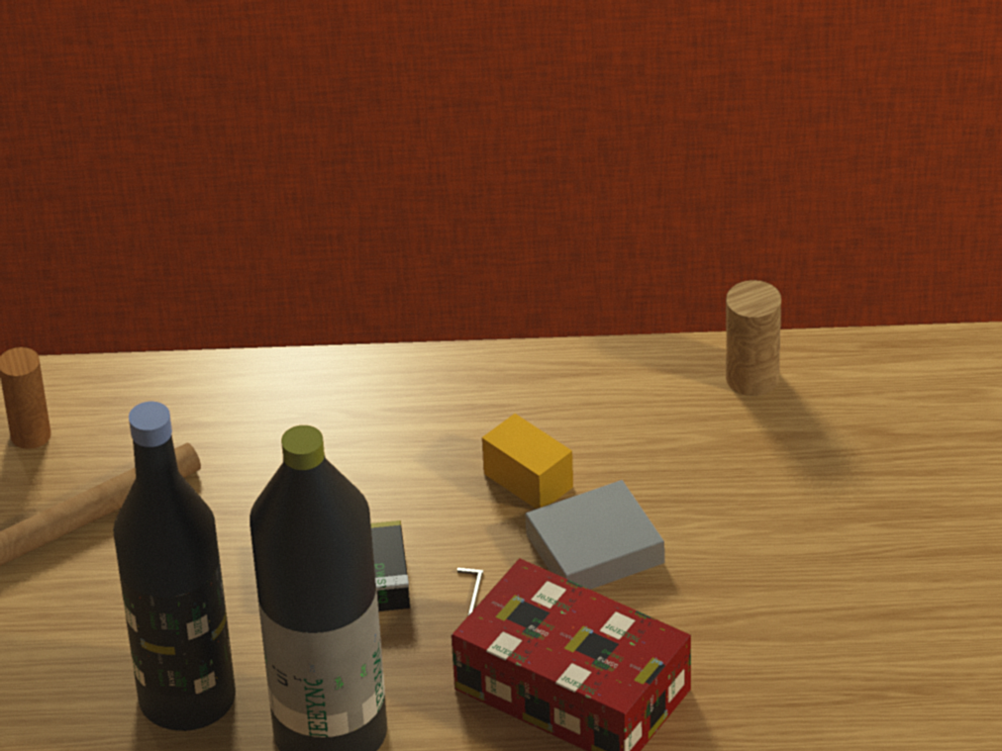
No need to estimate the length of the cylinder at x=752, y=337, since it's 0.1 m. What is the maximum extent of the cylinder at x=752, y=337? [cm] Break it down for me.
Real size ≈ 10.0 cm, as given
No estimate is needed, so the answer is 10.0 cm.
